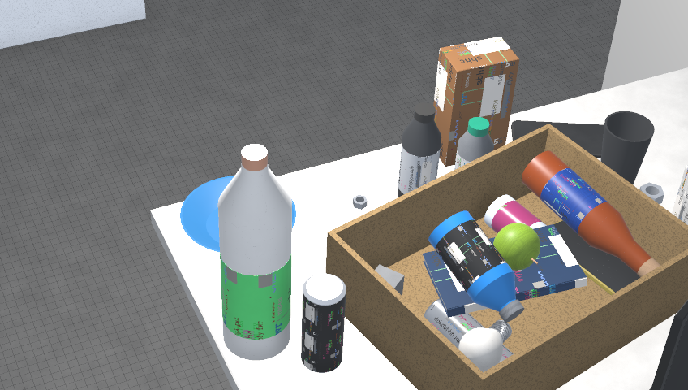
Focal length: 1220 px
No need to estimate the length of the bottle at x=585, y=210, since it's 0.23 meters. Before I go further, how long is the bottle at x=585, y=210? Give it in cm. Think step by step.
True size = 23.0 cm (given)
No estimate is needed, so the answer is 23.0 cm.
